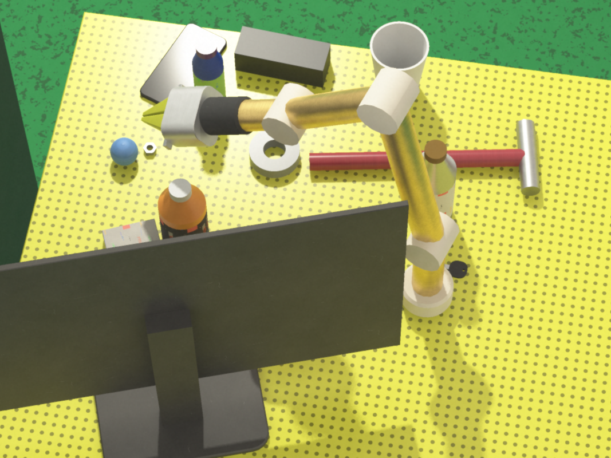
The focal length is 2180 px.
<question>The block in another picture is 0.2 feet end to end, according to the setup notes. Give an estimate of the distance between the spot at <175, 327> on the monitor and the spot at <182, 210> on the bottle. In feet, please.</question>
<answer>The distance from the spot at <175, 327> on the monitor to the spot at <182, 210> on the bottle is 1 foot.</answer>
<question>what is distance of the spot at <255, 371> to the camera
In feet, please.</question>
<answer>The spot at <255, 371> sits 9.6 feet from the camera.</answer>
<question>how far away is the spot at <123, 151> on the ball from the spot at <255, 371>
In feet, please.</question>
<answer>The direct distance between the spot at <123, 151> on the ball and the spot at <255, 371> works out to 1.2 feet.</answer>
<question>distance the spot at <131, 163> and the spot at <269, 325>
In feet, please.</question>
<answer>Taking depth into account, the spot at <131, 163> and the spot at <269, 325> are 1.5 feet apart.</answer>
